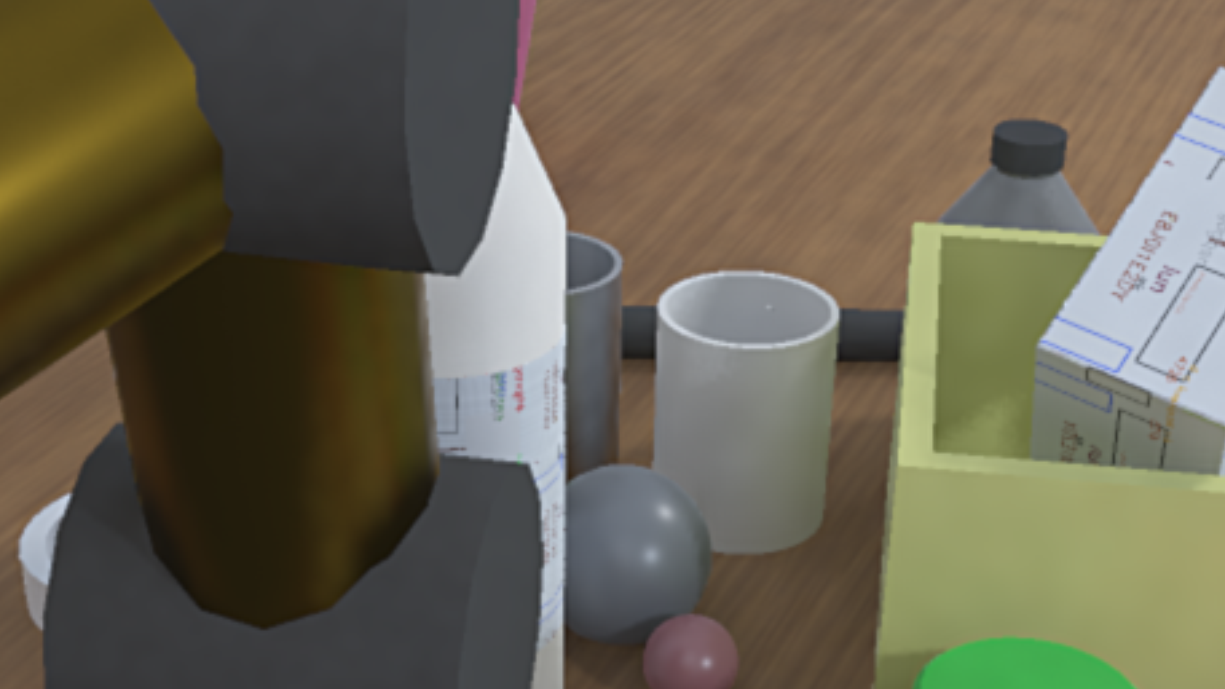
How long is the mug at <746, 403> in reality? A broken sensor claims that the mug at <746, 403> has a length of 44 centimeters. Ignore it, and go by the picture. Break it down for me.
Distance ≈ 87.5 cm
Edge pixels: (740, 553), (749, 272)
Size in the image = √((749 - 740)² + (553 - 272)²) = 281 px
Focal length ≈ 2170 px
Actual size = distance × size in the image / focal length = 87.5 × 281 / 2170 = 11.3 cm
